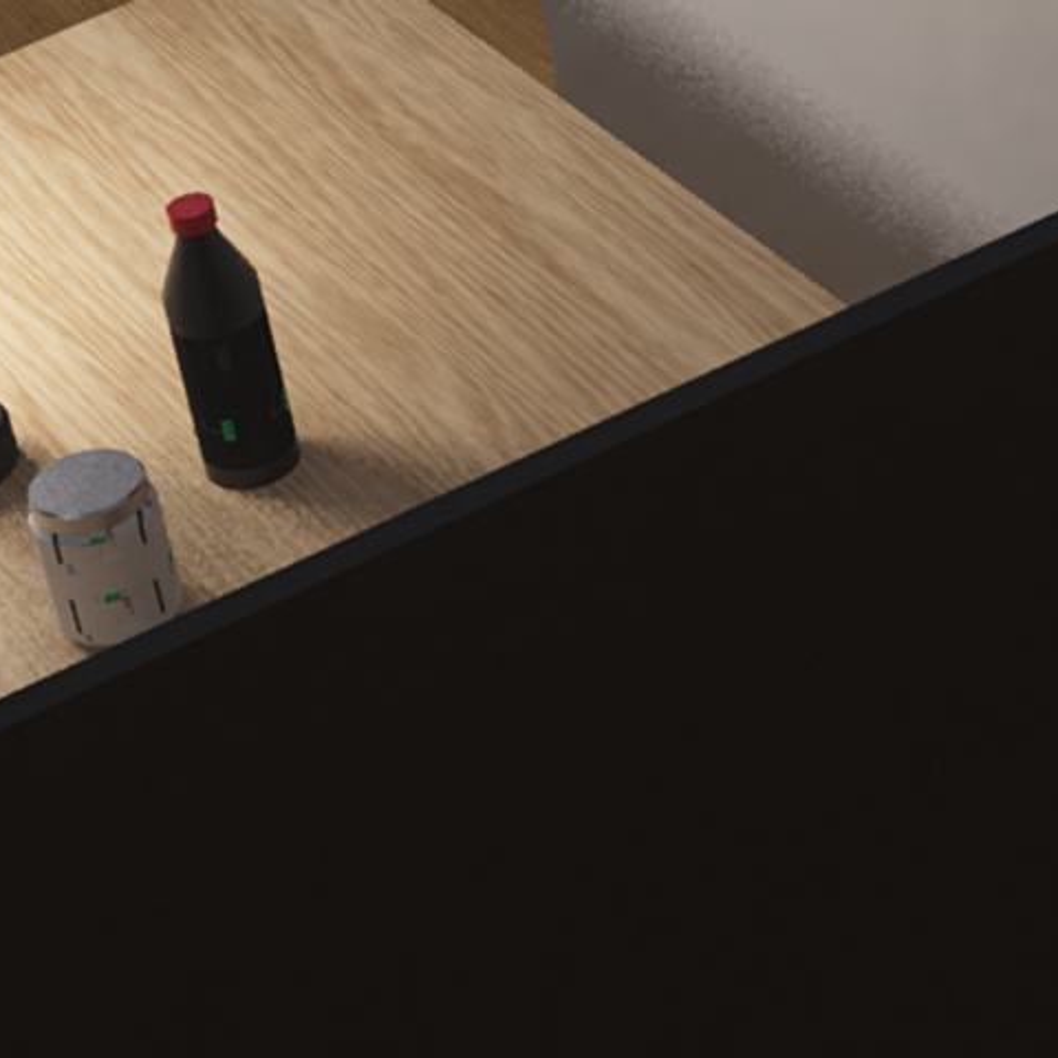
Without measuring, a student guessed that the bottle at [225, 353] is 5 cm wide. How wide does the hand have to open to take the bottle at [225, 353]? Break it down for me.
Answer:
Depth ≈ 290.6 cm
Endpoints: (174, 352), (269, 329)
Span in pixels = √((269 − 174)² + (352 − 329)²) = 98 px
Focal length ≈ 4750 px
Real span = depth × span in pixels / focal length = 290.6 × 98 / 4750 = 6.0 cm
